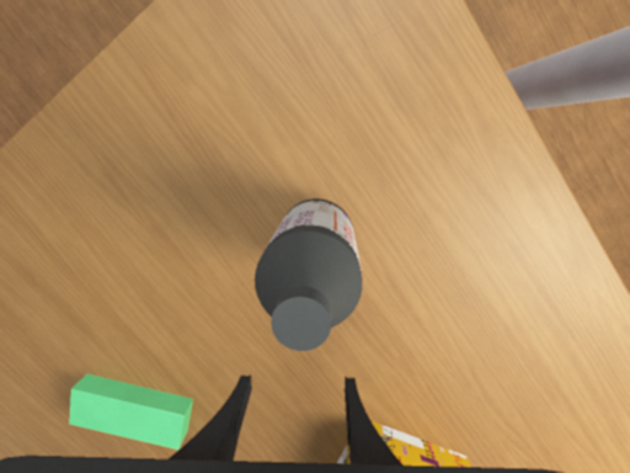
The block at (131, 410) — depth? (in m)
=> 0.375 metres
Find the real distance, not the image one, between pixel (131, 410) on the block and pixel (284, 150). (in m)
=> 0.31 metres
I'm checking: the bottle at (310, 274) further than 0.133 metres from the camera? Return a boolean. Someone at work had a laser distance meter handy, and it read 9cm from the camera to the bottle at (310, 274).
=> false
